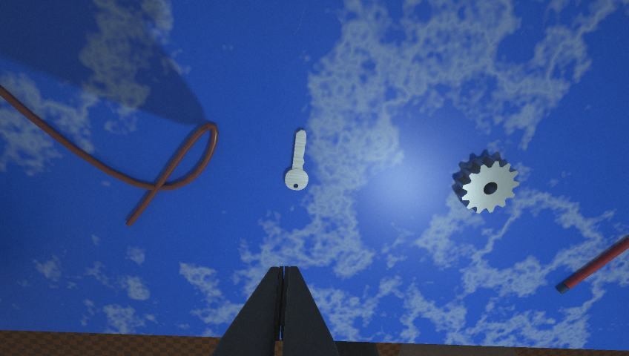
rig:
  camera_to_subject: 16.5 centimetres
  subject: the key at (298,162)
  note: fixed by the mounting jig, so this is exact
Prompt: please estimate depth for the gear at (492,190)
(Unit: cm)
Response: 17.4

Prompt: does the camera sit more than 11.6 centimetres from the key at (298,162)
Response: Yes.

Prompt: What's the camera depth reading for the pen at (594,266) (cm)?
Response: 20.7

